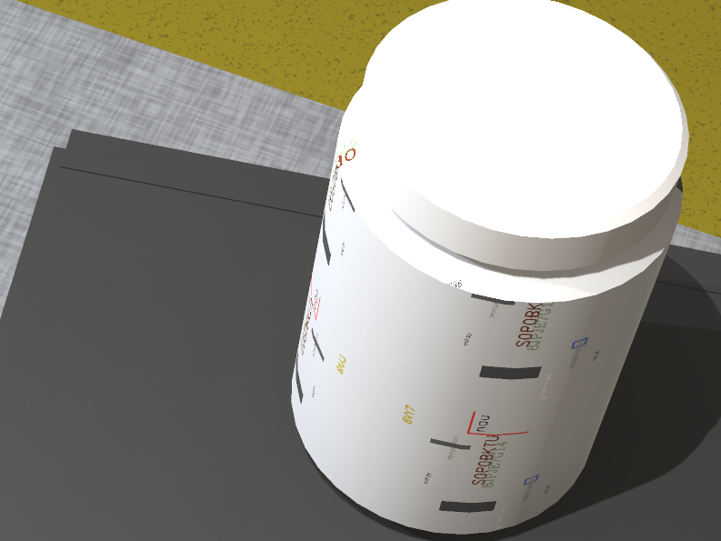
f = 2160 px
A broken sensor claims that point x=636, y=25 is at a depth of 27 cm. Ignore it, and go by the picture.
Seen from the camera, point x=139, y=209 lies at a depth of 59.9 cm.
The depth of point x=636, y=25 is 218.7 cm.
